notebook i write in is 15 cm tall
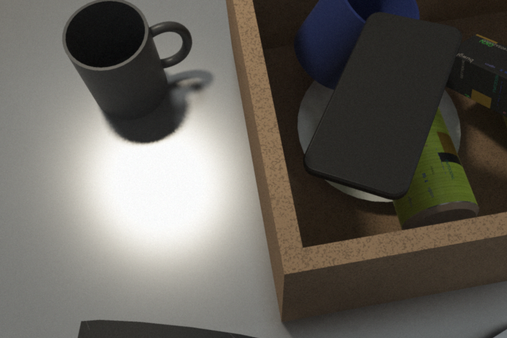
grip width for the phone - 7.3 cm
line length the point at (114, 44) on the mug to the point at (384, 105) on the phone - 32 cm
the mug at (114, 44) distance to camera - 58.2 cm
